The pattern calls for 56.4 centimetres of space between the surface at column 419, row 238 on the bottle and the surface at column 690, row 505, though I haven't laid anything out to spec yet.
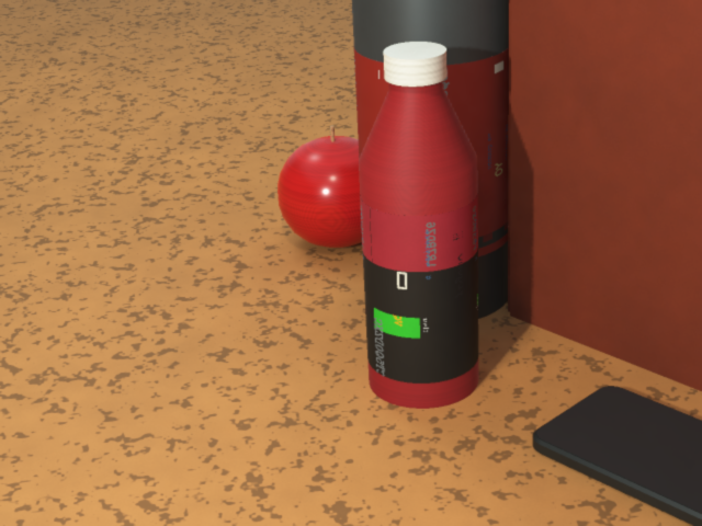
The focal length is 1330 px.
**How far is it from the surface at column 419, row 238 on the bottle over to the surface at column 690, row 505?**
About 17.6 centimetres.

